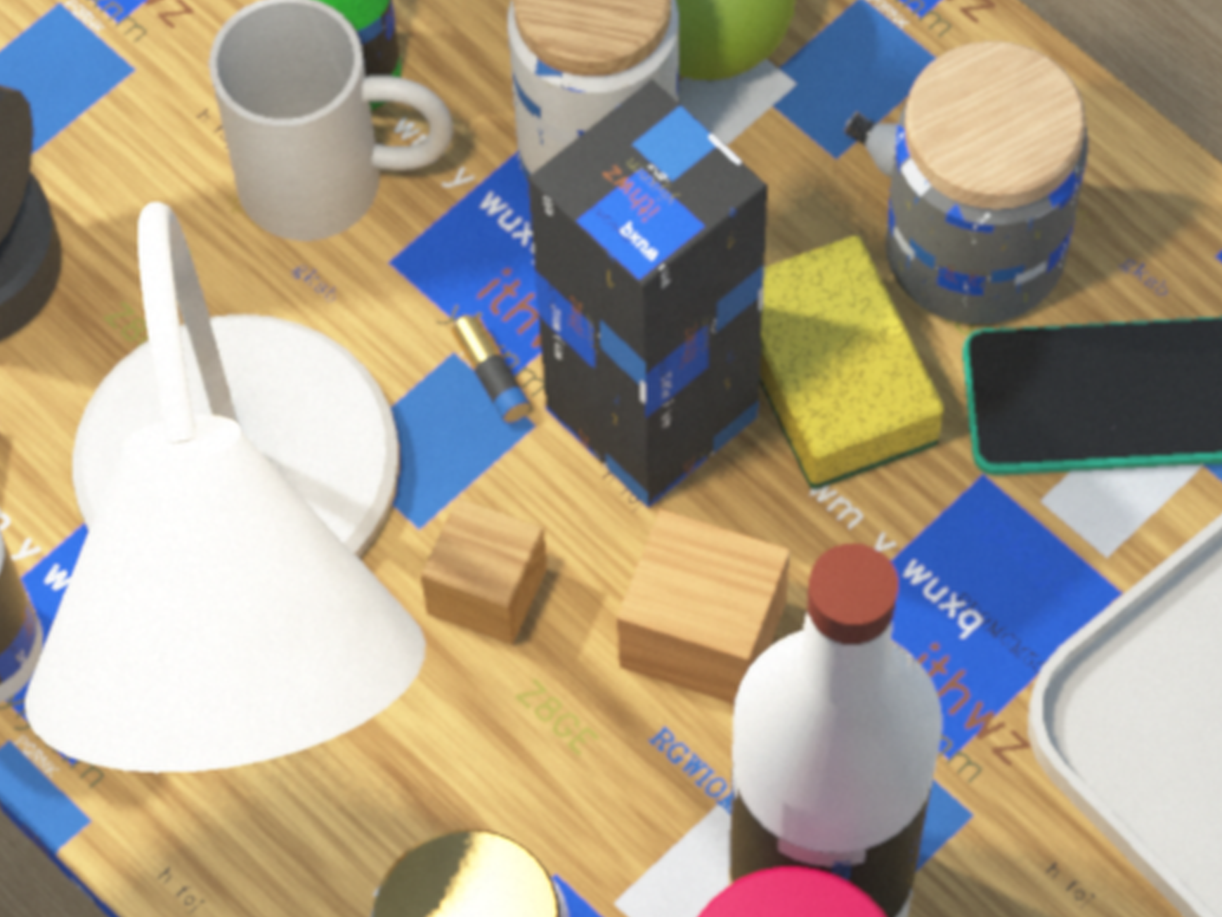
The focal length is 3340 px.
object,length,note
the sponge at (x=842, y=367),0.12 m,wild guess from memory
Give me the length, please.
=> Approximately 0.1 m
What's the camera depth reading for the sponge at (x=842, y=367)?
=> Approximately 1.44 m
